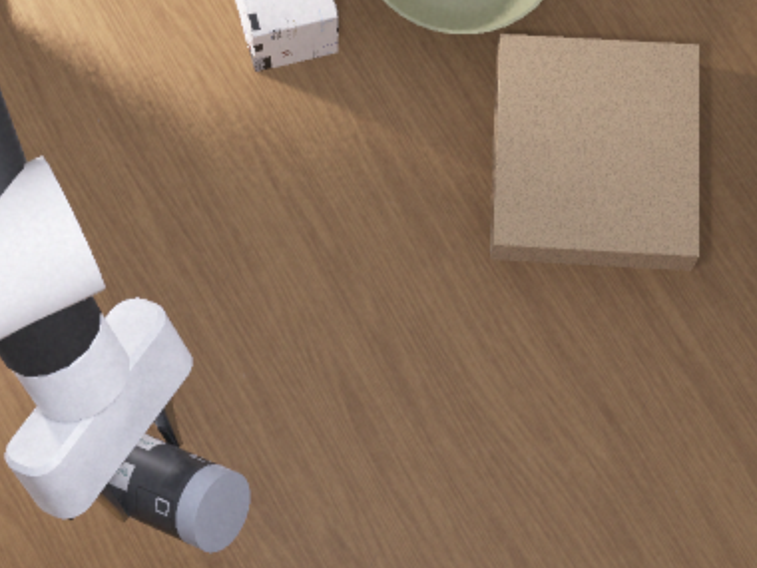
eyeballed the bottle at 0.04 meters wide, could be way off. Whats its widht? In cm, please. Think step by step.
Distance from the camera ≈ 144.2 cm
Endpoints: (164, 530), (196, 457)
Apparent size = sqrt((196 - 164)^2 + (530 - 457)^2) = 80 px
Focal length ≈ 2360 px
True size = distance from the camera * apparent size / focal length = 144.2 * 80 / 2360 = 4.9 cm
